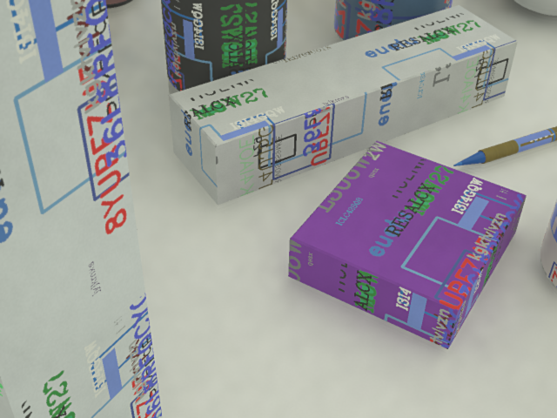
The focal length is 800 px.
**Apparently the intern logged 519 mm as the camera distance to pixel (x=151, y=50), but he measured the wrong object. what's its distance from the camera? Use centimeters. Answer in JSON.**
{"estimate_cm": 51.1}

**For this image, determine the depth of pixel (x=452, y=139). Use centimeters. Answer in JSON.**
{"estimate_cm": 44.5}

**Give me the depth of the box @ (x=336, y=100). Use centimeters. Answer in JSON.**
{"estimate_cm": 40.4}

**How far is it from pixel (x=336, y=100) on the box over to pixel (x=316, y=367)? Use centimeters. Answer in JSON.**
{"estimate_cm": 14.2}

